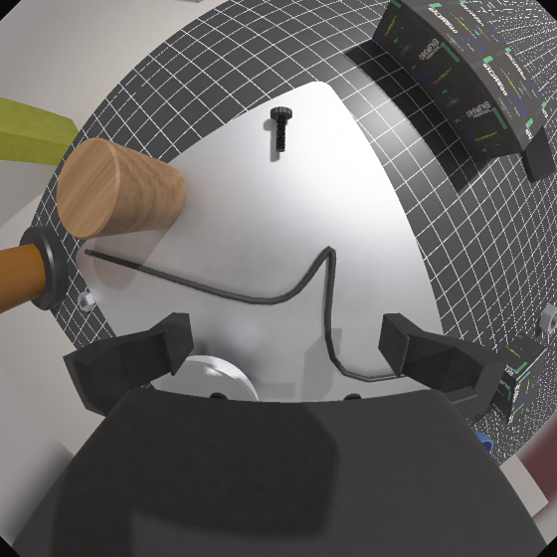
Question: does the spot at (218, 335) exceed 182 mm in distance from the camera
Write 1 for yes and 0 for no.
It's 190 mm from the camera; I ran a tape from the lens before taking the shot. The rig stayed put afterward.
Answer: 1

